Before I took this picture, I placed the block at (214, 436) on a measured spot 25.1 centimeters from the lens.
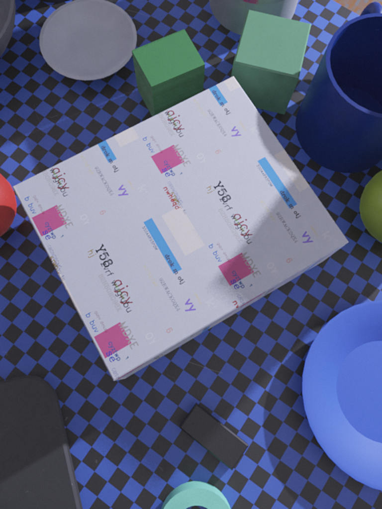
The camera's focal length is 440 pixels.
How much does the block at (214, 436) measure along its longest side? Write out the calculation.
Distance = 25.1 cm (from the question)
Edges: (187, 415), (240, 457)
Apparent size = sqrt((240 - 187)^2 + (457 - 415)^2) = 68 px
Real size = distance * apparent size / focal length = 25.1 * 68 / 440 = 3.9 cm
